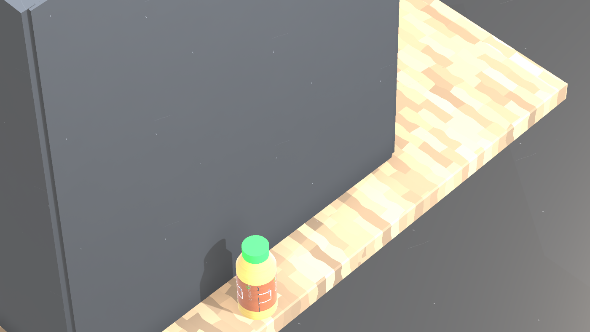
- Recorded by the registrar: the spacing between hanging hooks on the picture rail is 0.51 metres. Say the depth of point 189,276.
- It's about 2.41 metres away.
